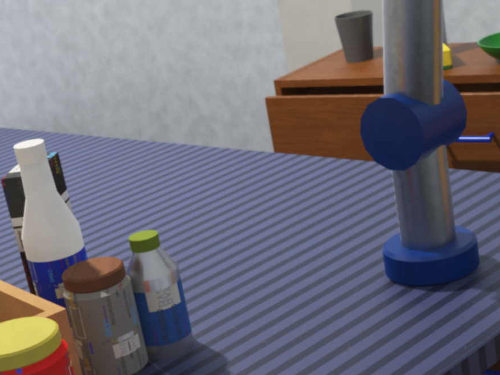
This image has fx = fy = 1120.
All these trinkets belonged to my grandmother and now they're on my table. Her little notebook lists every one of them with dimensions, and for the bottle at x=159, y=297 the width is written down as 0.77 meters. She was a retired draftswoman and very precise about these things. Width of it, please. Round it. That 0.77 meters doesn't fit this picture. I'd estimate 0.05 meters.
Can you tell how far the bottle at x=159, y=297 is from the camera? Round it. Somewhere near 1.12 meters.
